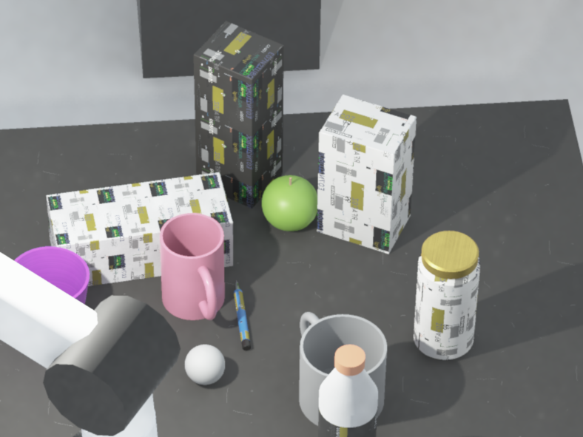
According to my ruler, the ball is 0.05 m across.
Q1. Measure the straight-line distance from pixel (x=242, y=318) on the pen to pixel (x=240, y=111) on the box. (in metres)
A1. 0.28

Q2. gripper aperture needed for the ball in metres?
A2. 0.05

